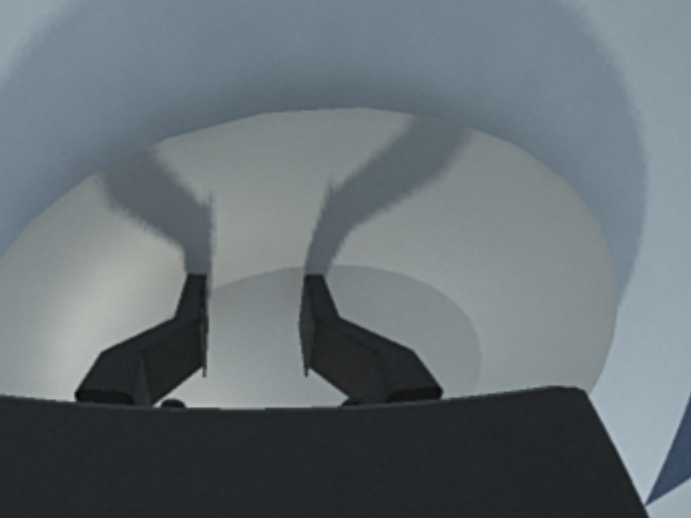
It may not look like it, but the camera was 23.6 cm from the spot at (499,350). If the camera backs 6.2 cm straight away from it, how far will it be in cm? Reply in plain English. That comes to 29.8 cm.
